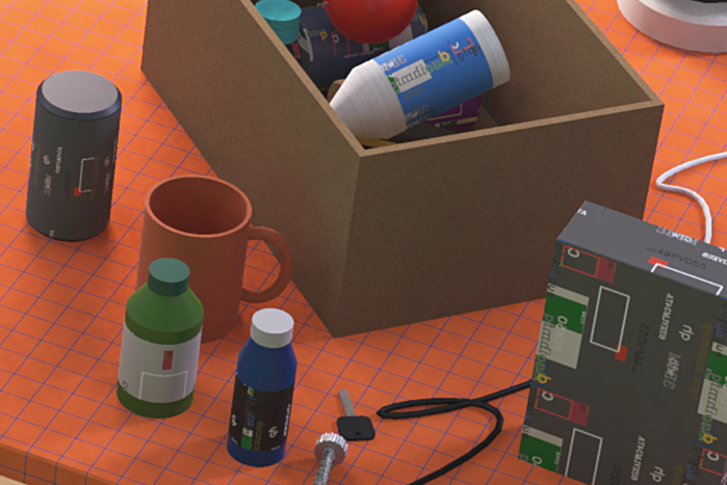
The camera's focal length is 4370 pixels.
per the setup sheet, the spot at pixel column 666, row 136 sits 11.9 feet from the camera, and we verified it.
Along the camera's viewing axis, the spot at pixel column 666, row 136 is 11.9 feet out.
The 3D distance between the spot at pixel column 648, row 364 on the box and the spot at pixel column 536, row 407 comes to 0.3 feet.
